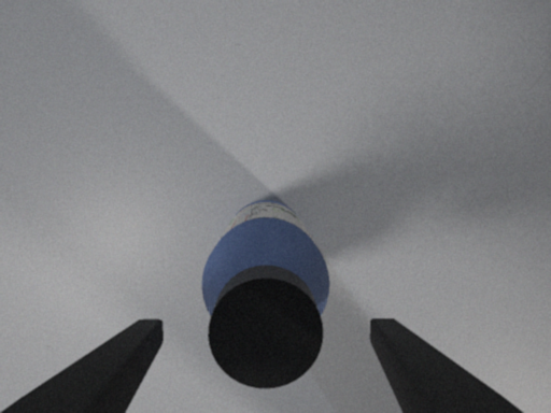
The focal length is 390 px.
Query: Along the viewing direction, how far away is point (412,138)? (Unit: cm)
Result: ~22.9 centimeters
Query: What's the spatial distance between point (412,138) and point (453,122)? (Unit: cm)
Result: ~2.6 centimeters
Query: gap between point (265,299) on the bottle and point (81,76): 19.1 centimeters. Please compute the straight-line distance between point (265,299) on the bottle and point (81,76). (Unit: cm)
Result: 19.1 centimeters
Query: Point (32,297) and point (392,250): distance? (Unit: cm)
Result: ~22.1 centimeters
